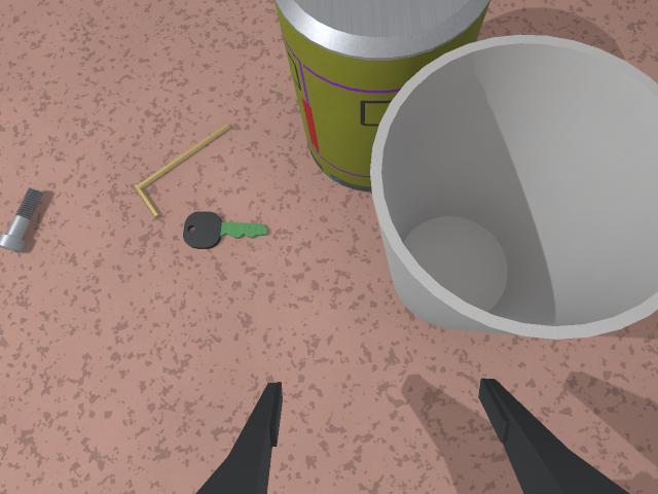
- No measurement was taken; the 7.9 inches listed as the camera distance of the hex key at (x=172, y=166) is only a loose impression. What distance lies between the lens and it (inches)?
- 9.6 inches
